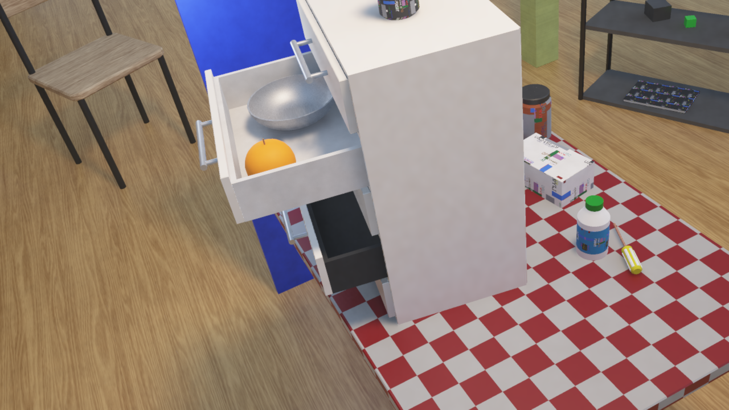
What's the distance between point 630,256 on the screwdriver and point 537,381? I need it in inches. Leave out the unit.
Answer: 12.2
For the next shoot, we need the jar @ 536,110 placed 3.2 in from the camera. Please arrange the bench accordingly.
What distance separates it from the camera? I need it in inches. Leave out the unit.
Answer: 58.1
